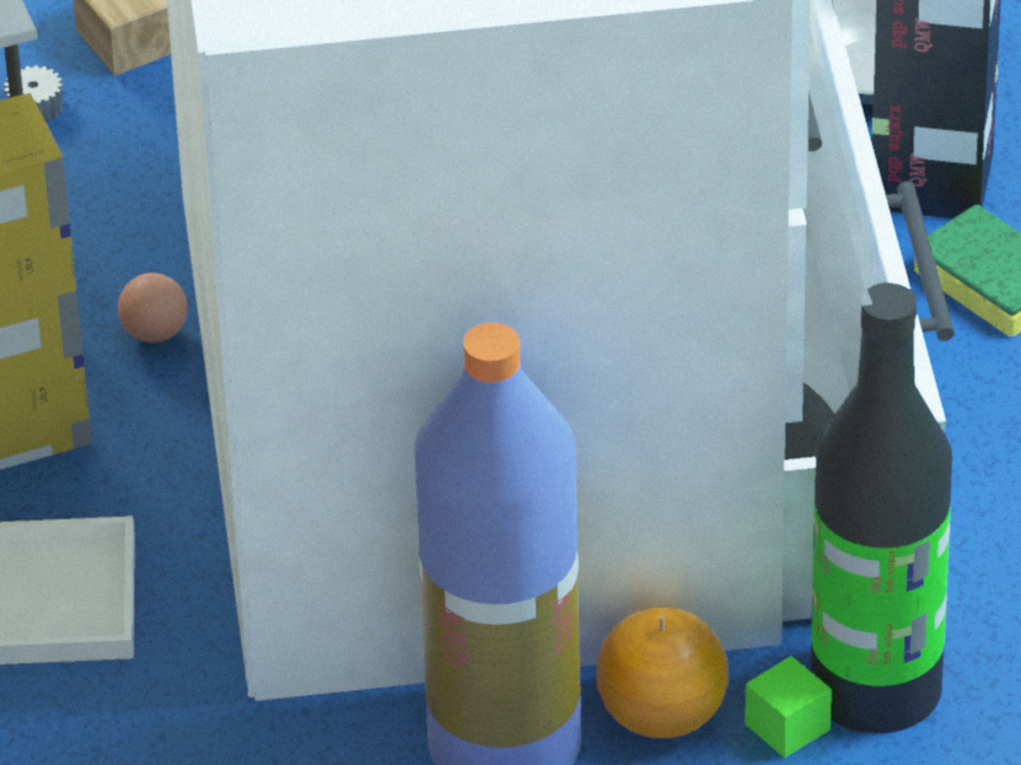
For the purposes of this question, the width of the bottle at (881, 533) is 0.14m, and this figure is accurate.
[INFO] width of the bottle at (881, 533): 0.14m
